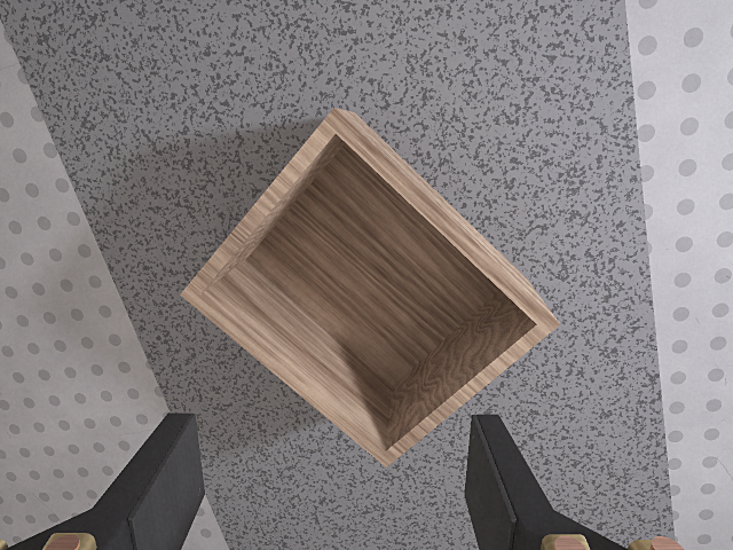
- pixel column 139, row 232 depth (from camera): 25.9 centimeters
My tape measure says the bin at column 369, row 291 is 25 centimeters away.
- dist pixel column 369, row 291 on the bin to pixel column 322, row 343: 3.7 centimeters
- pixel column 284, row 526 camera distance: 31.1 centimeters
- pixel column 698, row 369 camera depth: 24.7 centimeters
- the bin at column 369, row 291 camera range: 25 centimeters
